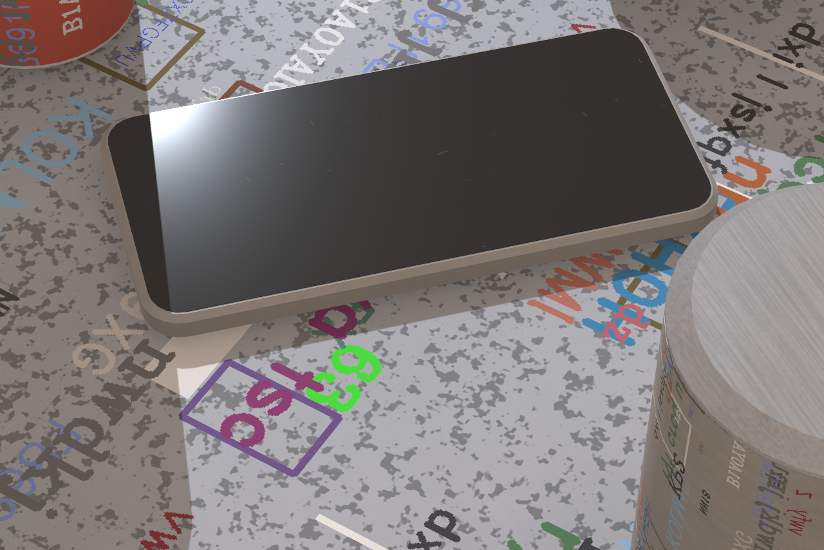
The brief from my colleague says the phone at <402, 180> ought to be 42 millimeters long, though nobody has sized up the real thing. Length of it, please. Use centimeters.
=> I'd say 14.1 cm.
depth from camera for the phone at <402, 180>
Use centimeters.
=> Roughly 57.3 cm from the viewpoint.
